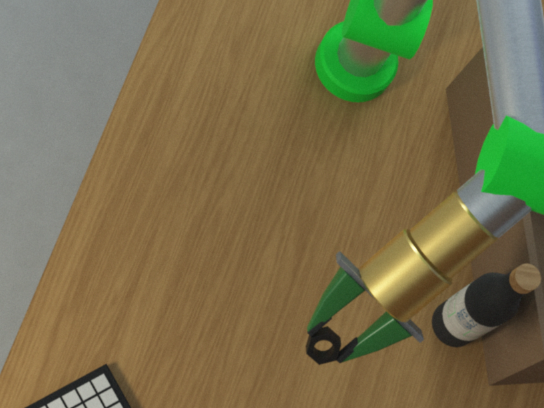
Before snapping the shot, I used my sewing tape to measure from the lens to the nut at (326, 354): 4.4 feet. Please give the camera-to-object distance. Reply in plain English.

Along the camera's viewing axis, the nut at (326, 354) is 4.4 feet out.

